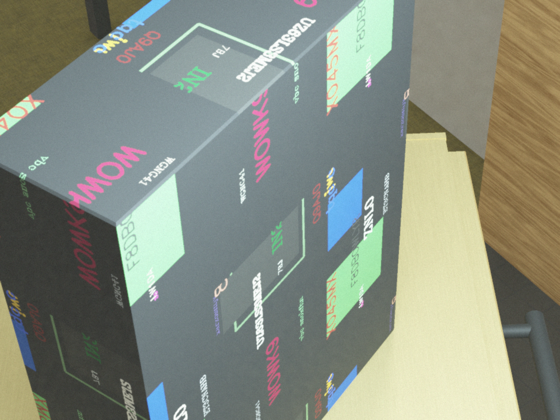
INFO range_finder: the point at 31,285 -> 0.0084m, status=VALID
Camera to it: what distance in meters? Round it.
0.0084m can't be right. It looks like about 0.4m.
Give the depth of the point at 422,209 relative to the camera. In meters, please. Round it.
It's about 0.65m away.
